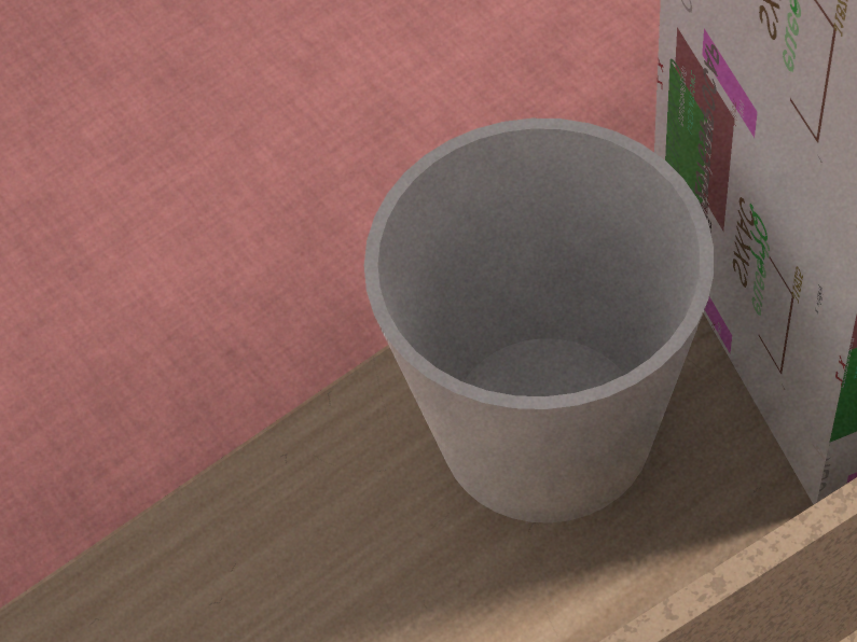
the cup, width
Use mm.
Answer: 73 mm
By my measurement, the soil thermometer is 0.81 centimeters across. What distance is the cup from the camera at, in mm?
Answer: 486 mm
